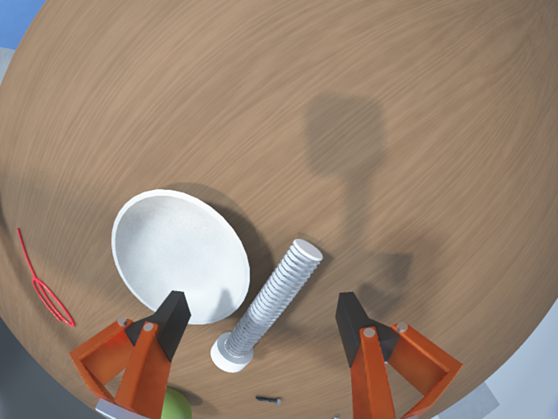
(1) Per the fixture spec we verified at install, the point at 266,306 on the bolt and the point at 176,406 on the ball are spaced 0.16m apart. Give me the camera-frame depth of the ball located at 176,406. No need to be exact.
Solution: about 0.13m
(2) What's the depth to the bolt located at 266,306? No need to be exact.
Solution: about 0.1m
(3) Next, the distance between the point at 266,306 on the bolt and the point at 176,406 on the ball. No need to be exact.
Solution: 0.16m
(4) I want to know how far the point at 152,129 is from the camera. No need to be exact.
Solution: about 0.09m
